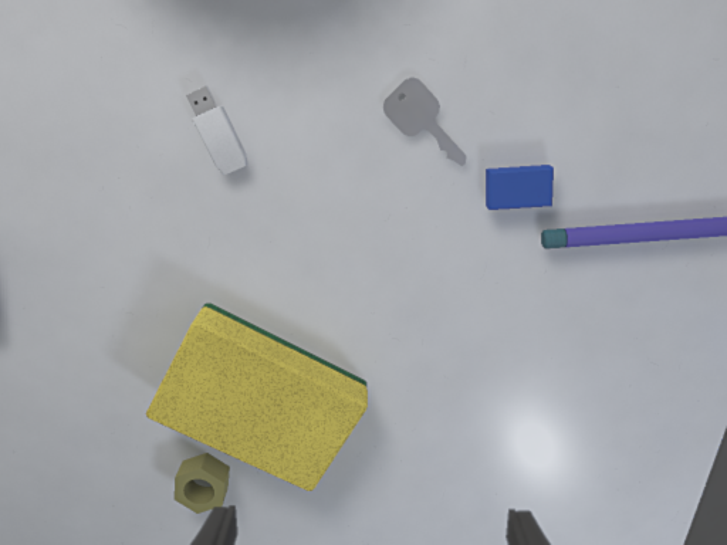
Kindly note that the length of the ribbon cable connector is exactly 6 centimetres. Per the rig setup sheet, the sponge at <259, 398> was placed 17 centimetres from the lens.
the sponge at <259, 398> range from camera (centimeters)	17
